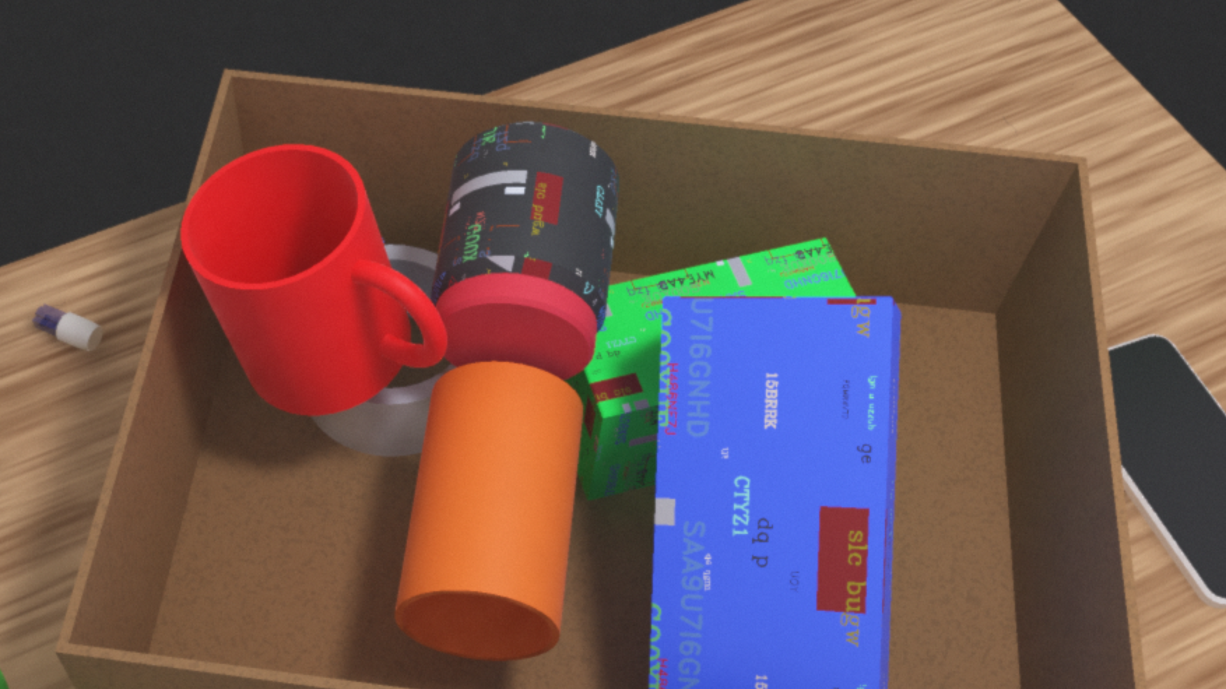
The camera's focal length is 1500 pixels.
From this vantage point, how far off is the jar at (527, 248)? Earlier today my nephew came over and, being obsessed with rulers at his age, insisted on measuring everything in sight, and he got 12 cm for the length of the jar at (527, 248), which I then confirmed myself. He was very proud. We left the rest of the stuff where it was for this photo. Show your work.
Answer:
Real size = 12.0 cm (as stated)
Opposite edges: (511, 360), (540, 122)
Apparent size = sqrt((540 - 511)**2 + (360 - 122)**2) = 240 px
Distance = focal length * real size / apparent size = 1500 * 12.0 / 240 = 75.0 cm
